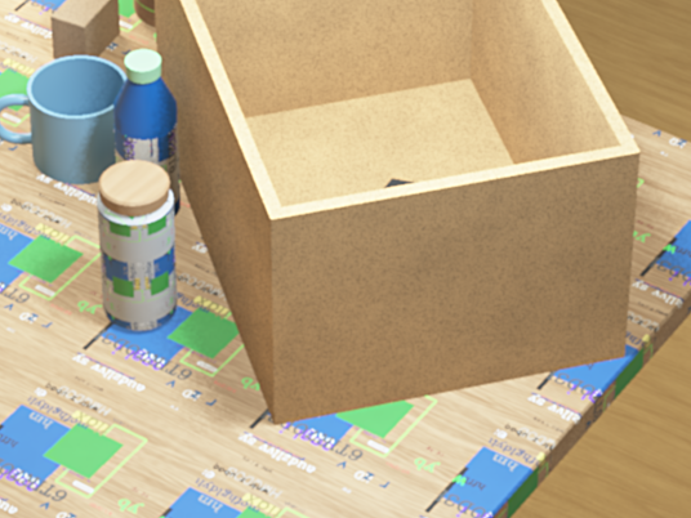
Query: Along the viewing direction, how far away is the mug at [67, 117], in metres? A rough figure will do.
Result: Seen from the camera, the mug at [67, 117] lies at a depth of 2.9 metres.
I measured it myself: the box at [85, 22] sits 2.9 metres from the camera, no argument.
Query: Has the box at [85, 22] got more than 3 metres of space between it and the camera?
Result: No.
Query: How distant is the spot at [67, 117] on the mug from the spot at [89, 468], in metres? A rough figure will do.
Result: Between the spot at [67, 117] on the mug and the spot at [89, 468], the distance is 0.3 metres.
